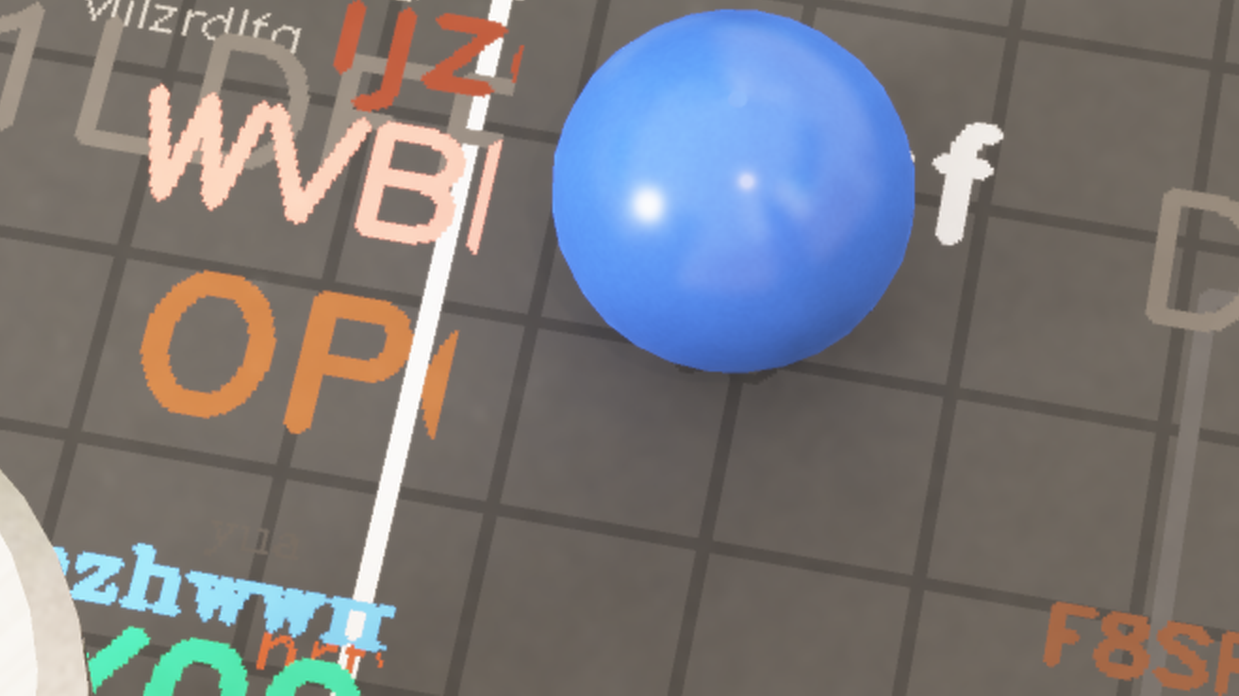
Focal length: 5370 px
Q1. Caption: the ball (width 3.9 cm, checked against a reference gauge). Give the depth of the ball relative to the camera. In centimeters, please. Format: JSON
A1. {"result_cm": 57}

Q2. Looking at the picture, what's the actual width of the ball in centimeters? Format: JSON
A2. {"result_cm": 3.9}

